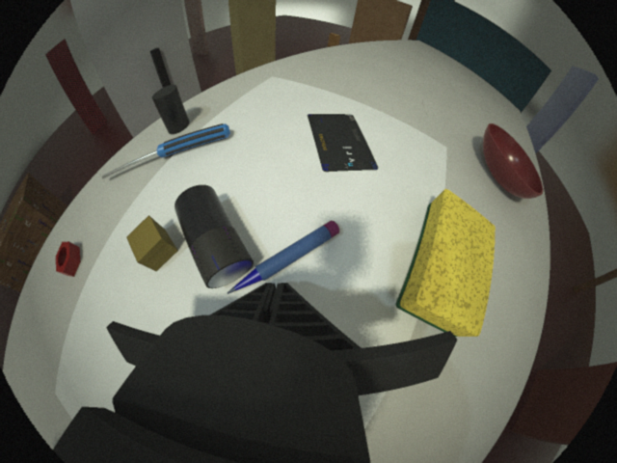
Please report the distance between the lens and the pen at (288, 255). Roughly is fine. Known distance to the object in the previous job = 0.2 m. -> About 0.13 m.
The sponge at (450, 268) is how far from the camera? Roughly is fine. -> Roughly 0.11 m.
